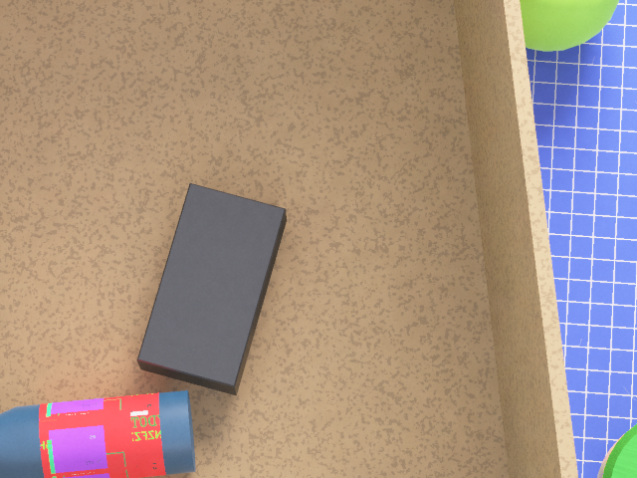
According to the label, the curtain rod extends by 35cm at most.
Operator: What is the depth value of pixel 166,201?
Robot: The z-distance from the camera to pixel 166,201 is 118.8cm.
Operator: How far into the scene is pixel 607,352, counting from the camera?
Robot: Pixel 607,352 has a depth from the camera of 117.4cm.
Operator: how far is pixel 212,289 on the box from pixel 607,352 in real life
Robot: The segment joining pixel 212,289 on the box and pixel 607,352 has a length of 21.7cm.
